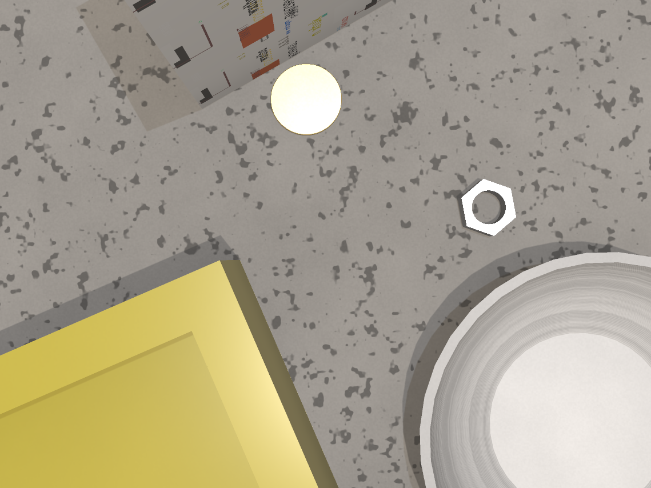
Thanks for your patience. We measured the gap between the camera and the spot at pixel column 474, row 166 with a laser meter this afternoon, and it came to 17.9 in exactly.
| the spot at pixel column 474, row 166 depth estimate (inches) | 17.9 |
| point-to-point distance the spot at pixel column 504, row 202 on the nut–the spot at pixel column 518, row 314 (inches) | 1.9 |
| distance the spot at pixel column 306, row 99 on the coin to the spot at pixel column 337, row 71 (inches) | 0.8 |
